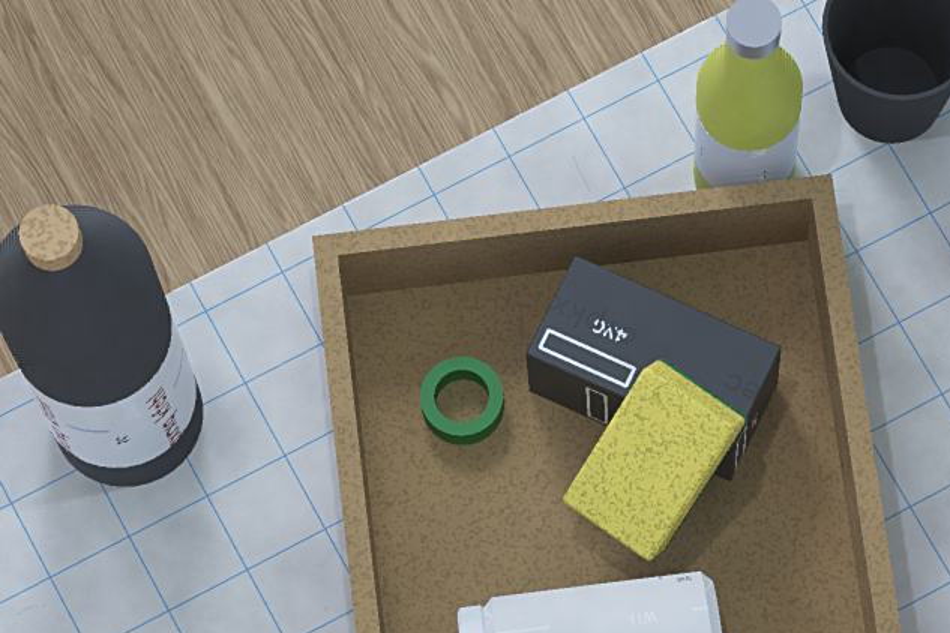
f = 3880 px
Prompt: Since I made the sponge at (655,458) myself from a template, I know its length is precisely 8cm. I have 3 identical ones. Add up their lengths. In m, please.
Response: 0.24 m.

